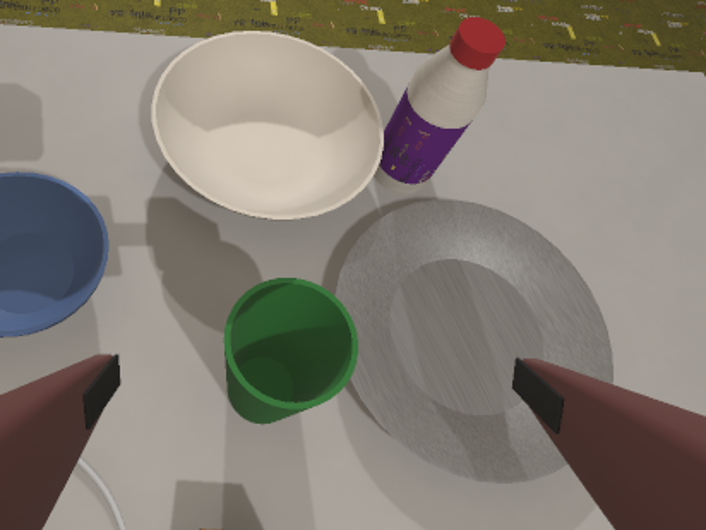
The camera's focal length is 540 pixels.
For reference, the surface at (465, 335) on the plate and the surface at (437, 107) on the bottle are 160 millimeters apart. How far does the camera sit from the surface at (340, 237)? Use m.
0.41 metres

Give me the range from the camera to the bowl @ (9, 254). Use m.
0.327 metres

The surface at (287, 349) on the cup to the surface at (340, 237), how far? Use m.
0.112 metres

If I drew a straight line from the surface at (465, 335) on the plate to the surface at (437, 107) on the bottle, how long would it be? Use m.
0.16 metres

